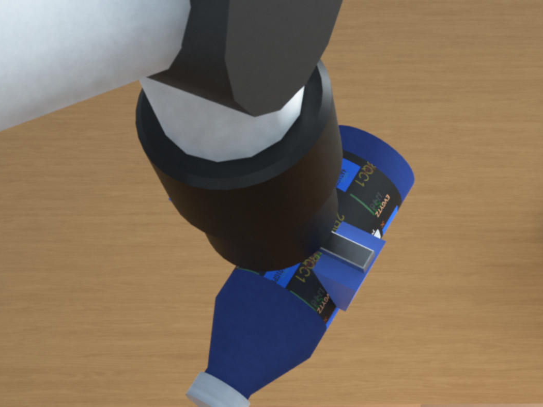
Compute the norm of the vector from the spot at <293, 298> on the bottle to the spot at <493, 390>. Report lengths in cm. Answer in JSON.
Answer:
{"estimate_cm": 144.9}
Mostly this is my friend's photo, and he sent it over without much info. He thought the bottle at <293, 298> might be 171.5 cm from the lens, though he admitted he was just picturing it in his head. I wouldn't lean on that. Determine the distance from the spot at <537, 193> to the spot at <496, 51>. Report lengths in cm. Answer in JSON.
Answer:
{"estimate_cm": 63}
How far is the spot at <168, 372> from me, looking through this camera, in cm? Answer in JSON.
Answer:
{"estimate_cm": 182.9}
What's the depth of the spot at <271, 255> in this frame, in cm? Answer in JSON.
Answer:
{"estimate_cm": 38.2}
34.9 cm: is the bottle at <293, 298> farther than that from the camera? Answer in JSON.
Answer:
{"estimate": true}
